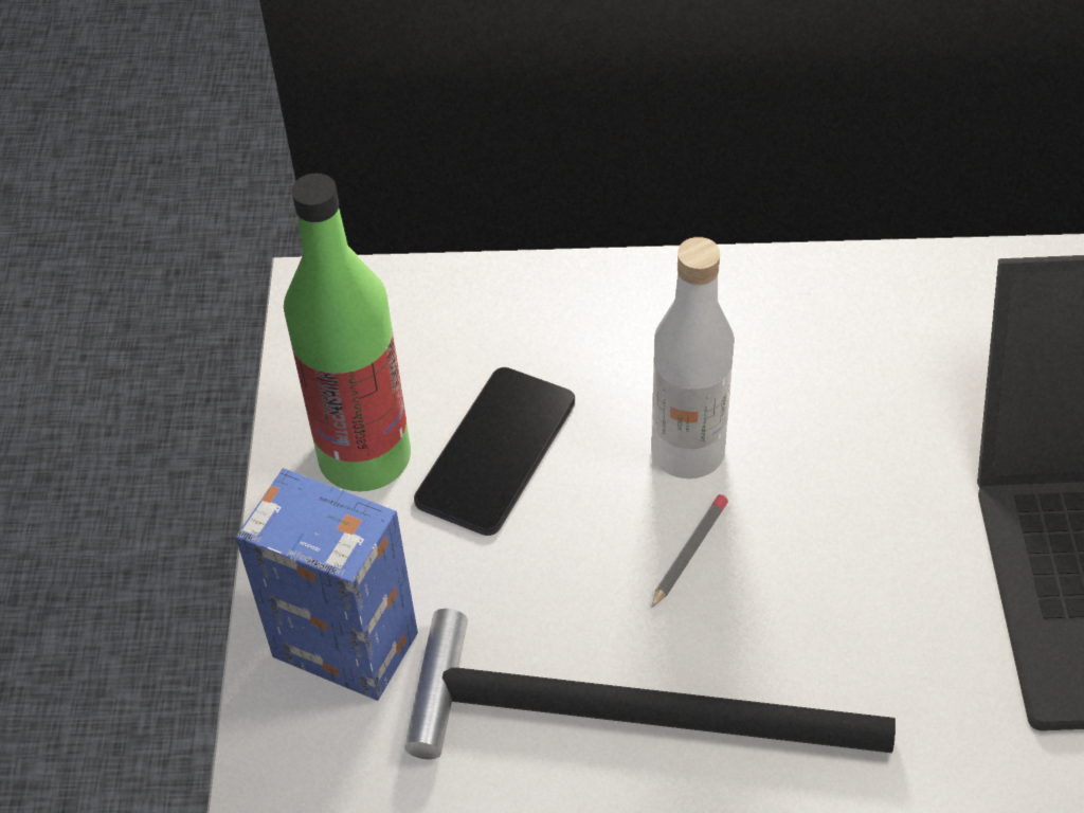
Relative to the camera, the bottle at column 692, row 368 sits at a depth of 1.28 m.
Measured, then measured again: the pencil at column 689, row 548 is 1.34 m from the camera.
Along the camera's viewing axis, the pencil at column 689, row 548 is 1.34 m out.
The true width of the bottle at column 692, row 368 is 0.06 m.
